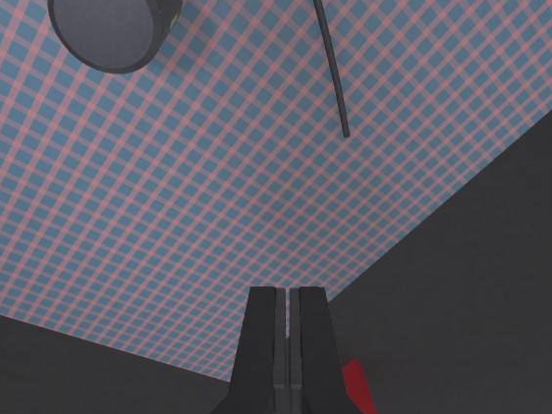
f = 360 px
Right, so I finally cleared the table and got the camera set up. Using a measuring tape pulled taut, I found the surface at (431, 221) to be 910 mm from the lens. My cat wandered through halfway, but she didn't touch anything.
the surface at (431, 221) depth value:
910 mm
